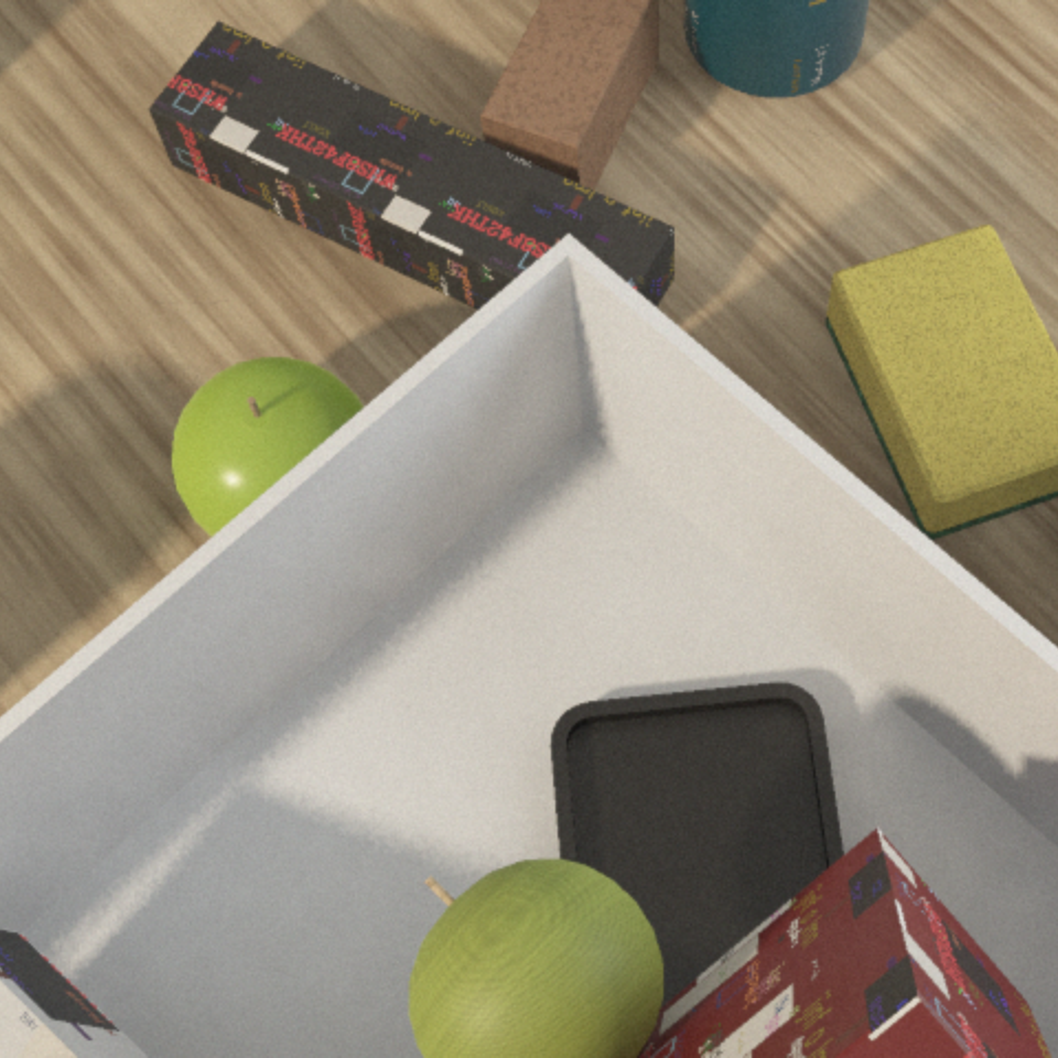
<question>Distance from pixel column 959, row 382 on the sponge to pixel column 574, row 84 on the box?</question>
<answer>Approximately 182 mm.</answer>
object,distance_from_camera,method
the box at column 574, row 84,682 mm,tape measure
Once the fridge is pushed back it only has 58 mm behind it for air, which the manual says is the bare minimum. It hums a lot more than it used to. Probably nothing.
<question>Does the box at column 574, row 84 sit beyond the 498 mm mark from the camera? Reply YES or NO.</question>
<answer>YES.</answer>
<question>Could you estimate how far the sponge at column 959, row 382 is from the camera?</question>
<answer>Approximately 644 mm.</answer>
